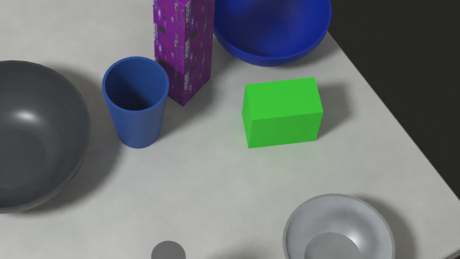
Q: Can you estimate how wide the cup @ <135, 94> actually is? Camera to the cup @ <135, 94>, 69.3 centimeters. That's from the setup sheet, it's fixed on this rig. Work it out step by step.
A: Distance from the camera = 69.3 cm, as given
Edge pixels: (109, 111), (168, 91)
Span in the image = √((168 − 109)² + (111 − 91)²) = 62 px
Focal length ≈ 950 px
Actual span = distance from the camera × span in the image / focal length = 69.3 × 62 / 950 = 4.5 cm
